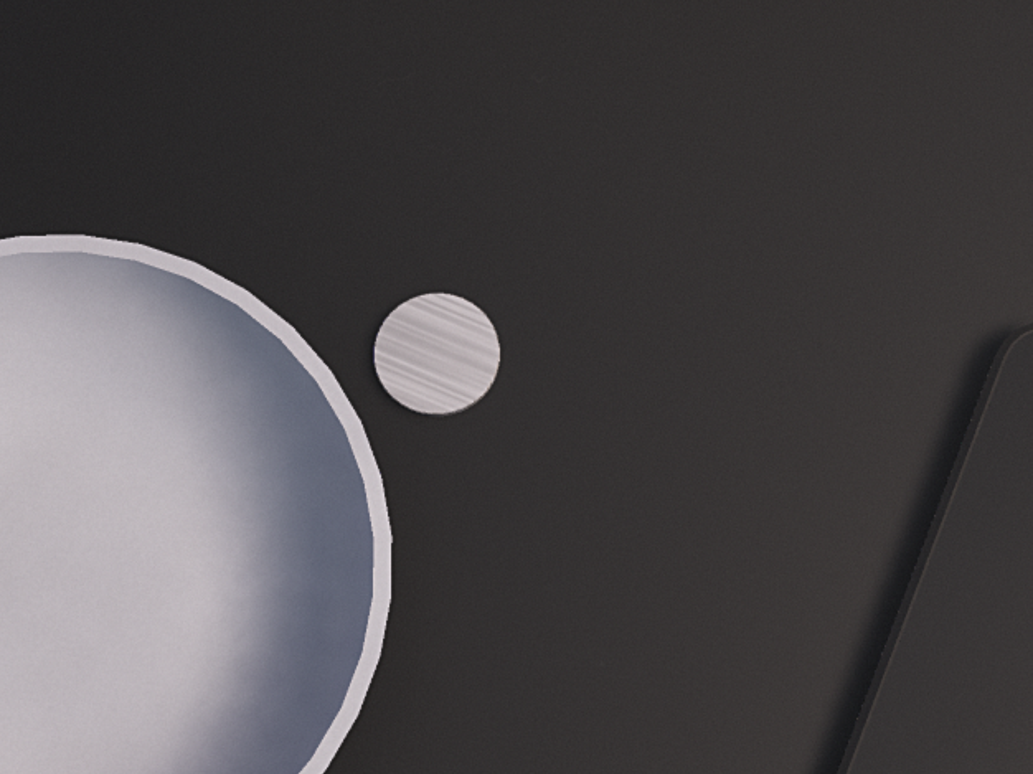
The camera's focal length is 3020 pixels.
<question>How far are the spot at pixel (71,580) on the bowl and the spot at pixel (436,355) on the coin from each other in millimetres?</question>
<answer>76 millimeters</answer>
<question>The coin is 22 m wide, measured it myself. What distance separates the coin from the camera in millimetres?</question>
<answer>541 millimeters</answer>
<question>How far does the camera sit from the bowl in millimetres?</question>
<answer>529 millimeters</answer>
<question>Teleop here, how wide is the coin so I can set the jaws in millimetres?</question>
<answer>I think there's been a mix-up: it looks like 22 millimeters, not 22 m.</answer>
